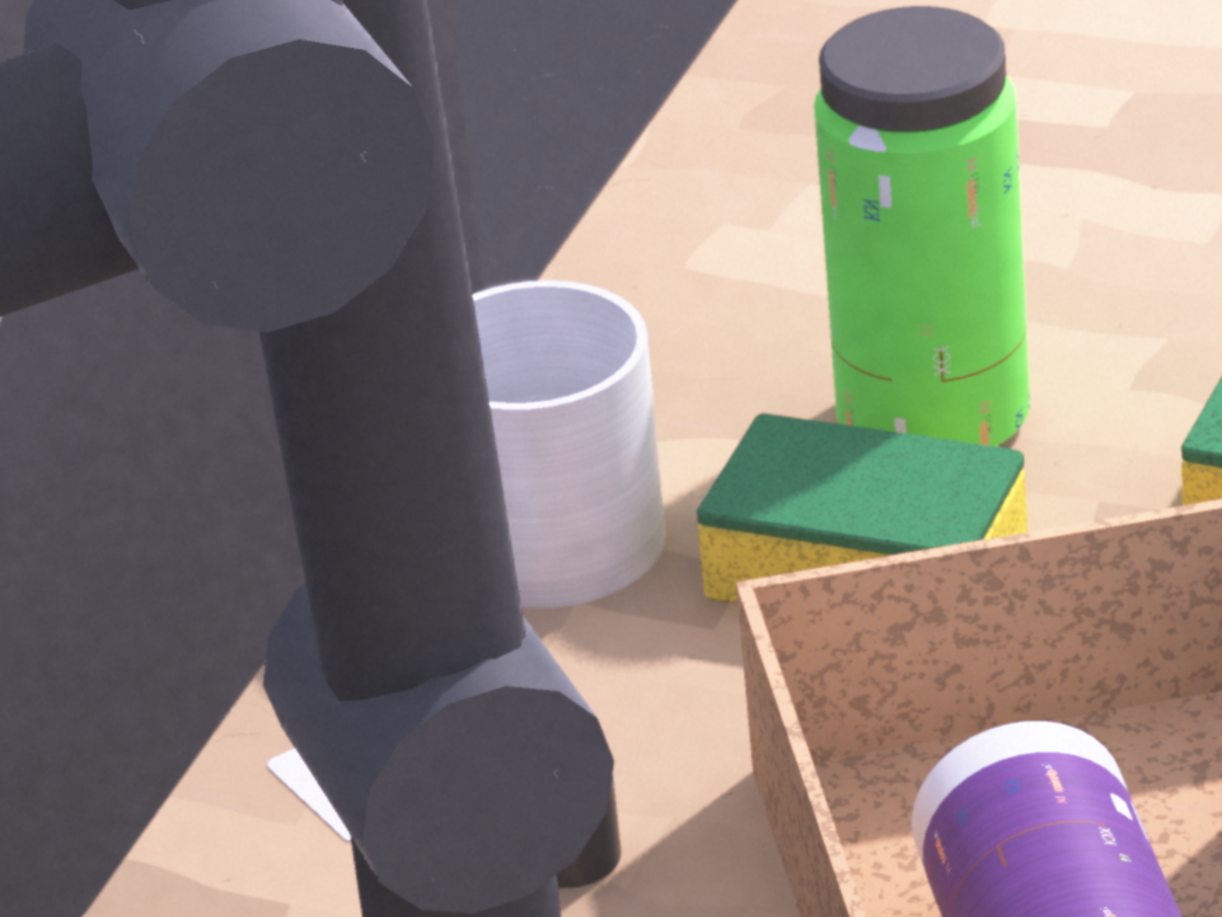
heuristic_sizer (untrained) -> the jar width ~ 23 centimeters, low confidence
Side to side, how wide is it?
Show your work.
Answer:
Distance ≈ 173.2 cm
Edges: (822, 231), (1021, 222)
Size in pixels = √((1021 − 822)² + (231 − 222)²) = 199 px
Focal length ≈ 5120 px
Physical size = distance × size in pixels / focal length = 173.2 × 199 / 5120 = 6.7 cm
